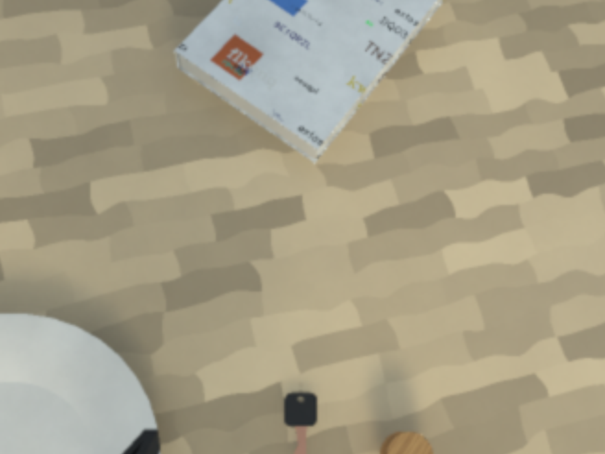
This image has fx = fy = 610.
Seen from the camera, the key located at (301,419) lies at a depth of 404 millimetres.
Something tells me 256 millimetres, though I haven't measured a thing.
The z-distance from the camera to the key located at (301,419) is 404 millimetres.
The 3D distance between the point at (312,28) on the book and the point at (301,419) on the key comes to 290 millimetres.
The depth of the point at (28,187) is 447 millimetres.
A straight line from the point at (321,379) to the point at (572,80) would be 326 millimetres long.
